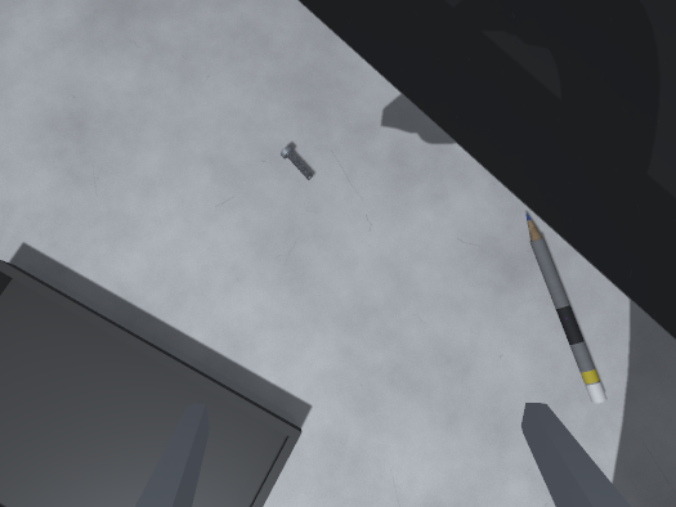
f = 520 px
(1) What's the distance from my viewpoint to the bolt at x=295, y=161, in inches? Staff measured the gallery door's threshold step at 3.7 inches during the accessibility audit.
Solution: About 14.2 inches
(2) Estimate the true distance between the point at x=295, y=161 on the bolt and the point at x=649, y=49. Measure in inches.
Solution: About 61 inches
